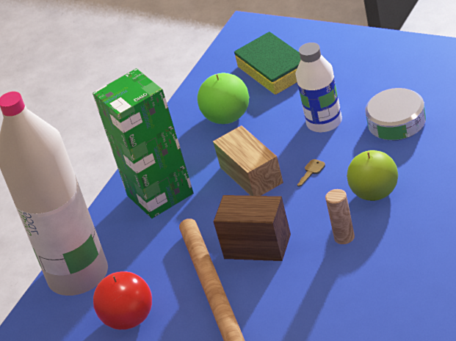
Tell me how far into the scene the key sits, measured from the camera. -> Its depth is about 2.07 metres.
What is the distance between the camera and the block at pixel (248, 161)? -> That's 2.04 metres.
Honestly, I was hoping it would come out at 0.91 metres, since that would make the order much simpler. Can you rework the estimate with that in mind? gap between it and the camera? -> I'd estimate 2.04 metres.
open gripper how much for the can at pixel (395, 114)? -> I'd put it at 0.08 metres.
